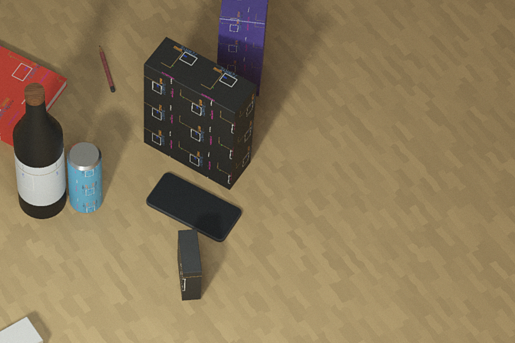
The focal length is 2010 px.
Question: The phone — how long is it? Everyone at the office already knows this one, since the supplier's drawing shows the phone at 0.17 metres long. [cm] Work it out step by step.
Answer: Real size = 17.0 cm (from the question)
There's nothing to calculate: the length is 17.0 cm.
